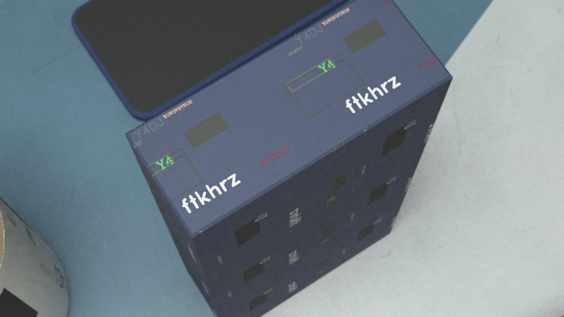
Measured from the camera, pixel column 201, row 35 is 452 millimetres away.
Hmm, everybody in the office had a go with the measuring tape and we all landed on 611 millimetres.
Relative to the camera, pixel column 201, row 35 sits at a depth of 611 millimetres.
